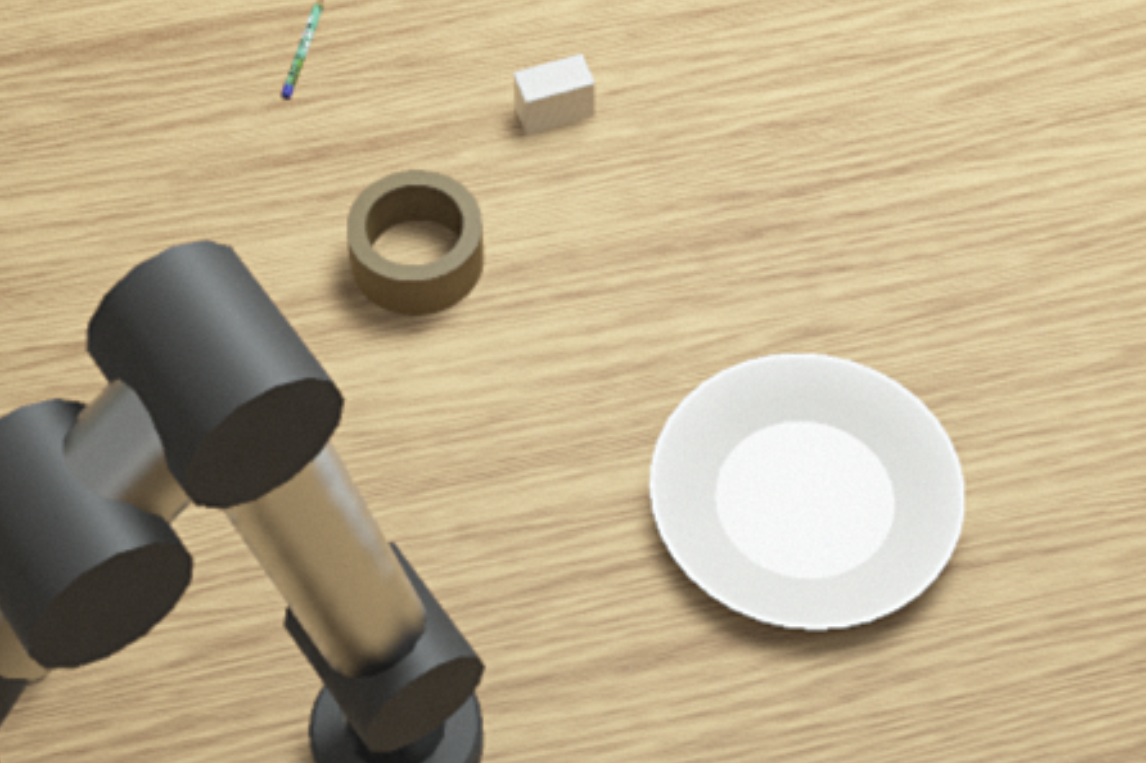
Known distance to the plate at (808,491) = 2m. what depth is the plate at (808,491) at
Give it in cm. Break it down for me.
Depth = 200.0 cm (as stated)
No estimate is needed, so the answer is 200.0 cm.
